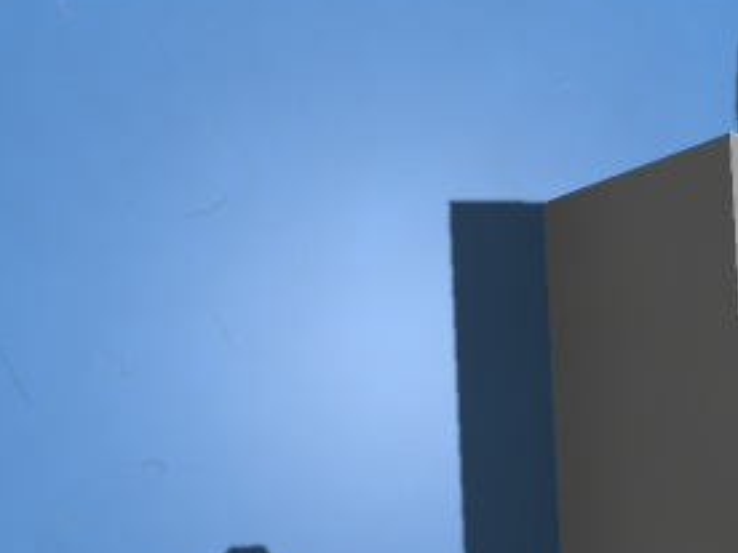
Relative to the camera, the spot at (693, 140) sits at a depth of 24.2 centimetres.
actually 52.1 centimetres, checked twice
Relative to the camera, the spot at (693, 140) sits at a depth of 52.1 centimetres.
